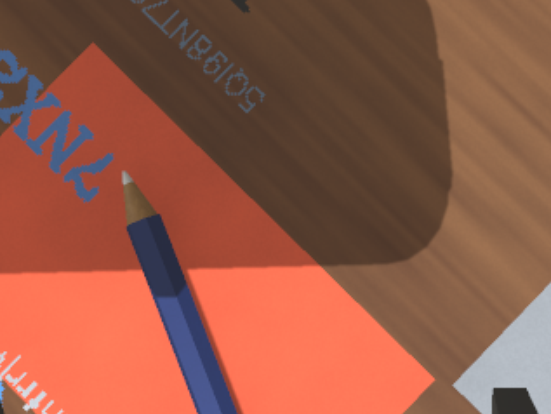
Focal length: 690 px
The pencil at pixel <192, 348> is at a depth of 0.194 m.
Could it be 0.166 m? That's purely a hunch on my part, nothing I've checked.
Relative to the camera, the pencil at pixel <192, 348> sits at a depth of 0.194 m.
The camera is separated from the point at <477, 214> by 0.19 m.
